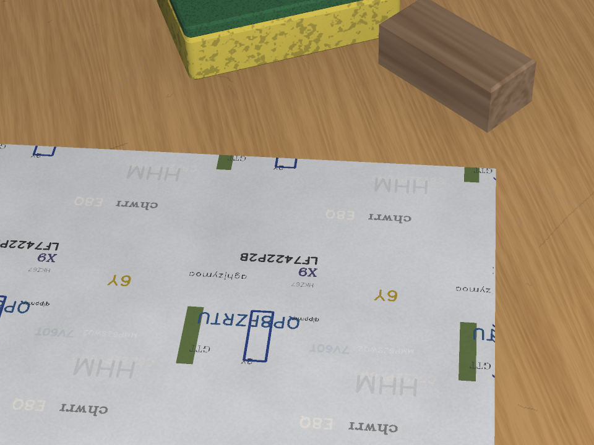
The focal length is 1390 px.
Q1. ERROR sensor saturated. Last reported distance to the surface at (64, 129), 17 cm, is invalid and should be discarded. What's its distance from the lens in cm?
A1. Approximately 58 cm.

